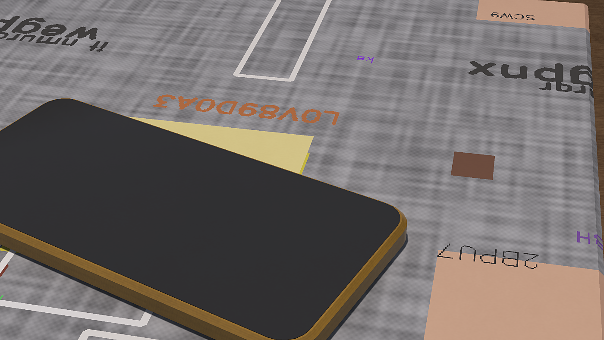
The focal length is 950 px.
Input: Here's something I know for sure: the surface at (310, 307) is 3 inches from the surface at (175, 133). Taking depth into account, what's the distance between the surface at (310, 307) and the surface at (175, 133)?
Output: 3 inches.
